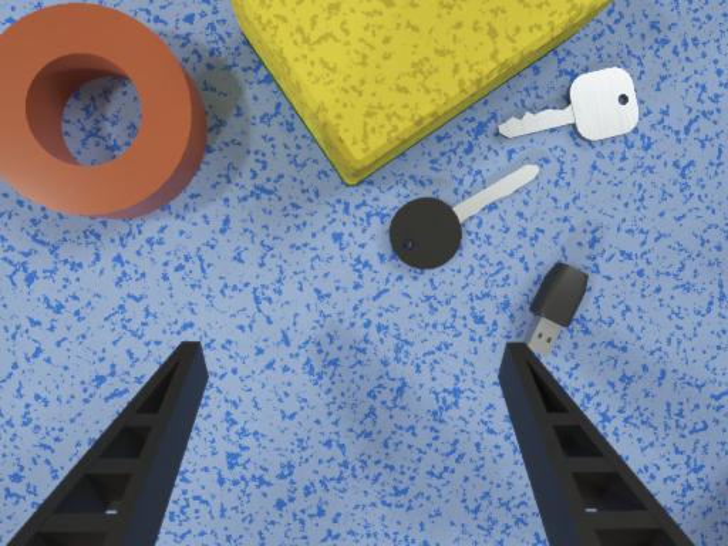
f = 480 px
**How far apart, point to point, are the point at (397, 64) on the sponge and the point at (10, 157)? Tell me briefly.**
Around 0.112 m, point to point.

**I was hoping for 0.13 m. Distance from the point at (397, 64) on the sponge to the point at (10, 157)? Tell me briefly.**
They're about 0.112 m apart.

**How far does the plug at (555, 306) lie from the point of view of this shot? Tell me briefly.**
About 0.162 m from the camera.

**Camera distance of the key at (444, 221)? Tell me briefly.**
Roughly 0.164 m.

